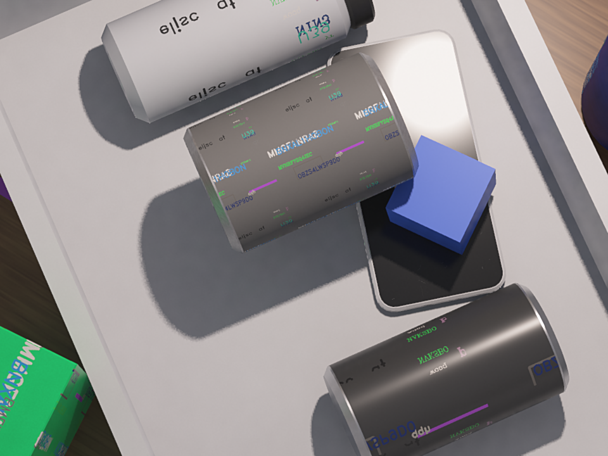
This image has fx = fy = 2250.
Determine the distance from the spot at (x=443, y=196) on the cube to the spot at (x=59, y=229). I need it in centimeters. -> 22.3
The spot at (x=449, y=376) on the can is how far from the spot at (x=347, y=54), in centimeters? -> 20.7
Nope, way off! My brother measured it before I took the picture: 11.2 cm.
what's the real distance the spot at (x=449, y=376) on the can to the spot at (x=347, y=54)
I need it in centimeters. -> 11.2
